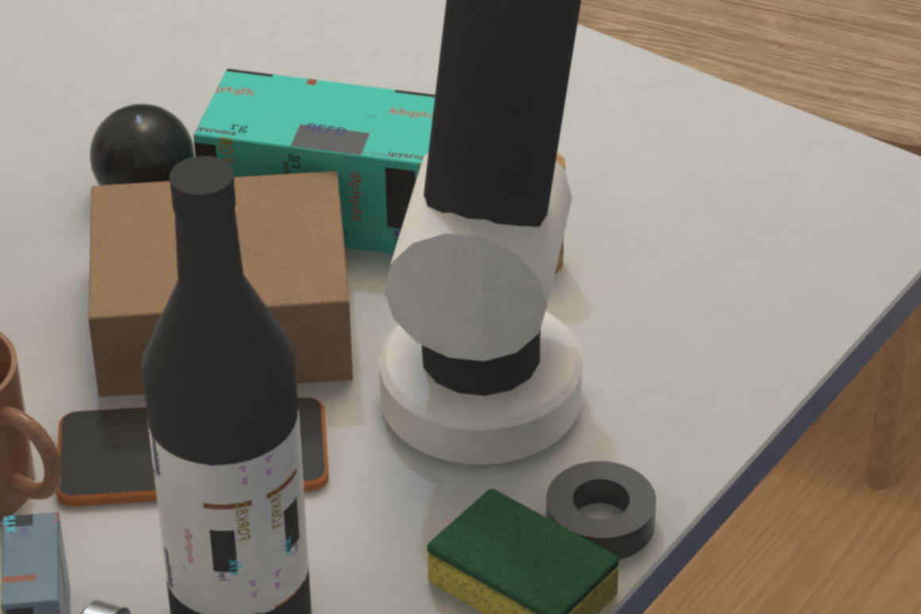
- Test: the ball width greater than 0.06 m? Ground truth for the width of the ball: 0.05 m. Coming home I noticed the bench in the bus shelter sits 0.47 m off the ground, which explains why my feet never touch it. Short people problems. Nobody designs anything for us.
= No
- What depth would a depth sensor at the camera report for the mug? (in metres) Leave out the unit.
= 1.17
